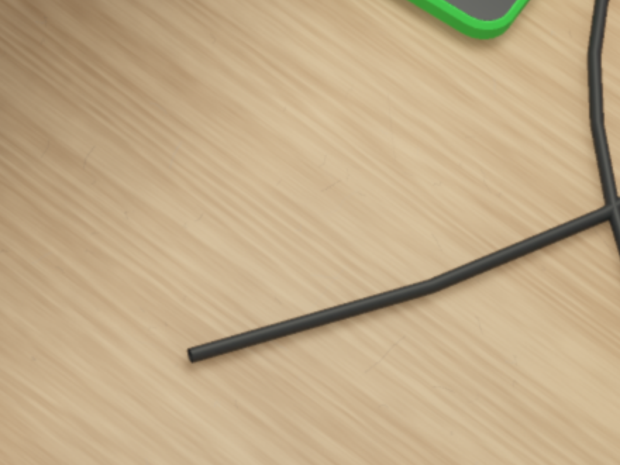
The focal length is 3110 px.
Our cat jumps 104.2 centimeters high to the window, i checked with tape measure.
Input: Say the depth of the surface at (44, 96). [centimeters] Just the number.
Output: 88
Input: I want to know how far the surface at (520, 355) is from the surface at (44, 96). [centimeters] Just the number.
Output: 15.3
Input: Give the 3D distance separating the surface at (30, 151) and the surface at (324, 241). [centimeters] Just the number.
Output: 8.6
